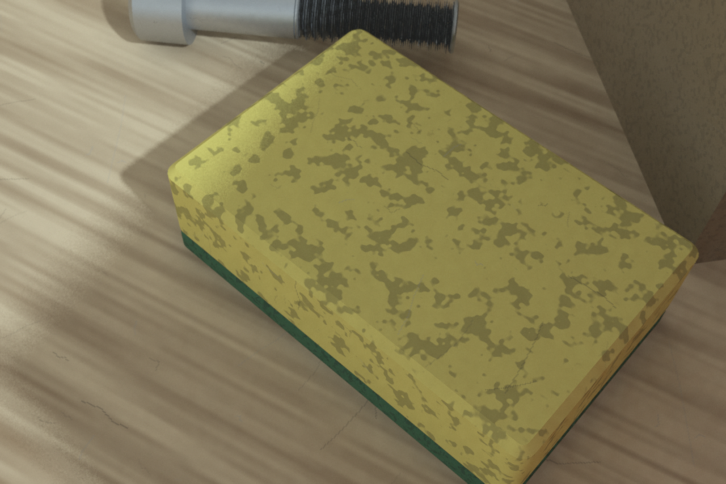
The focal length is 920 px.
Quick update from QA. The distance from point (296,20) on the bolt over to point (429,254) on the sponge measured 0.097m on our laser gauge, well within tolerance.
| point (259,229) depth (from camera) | 0.203m |
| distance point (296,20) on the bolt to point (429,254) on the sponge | 0.097m |
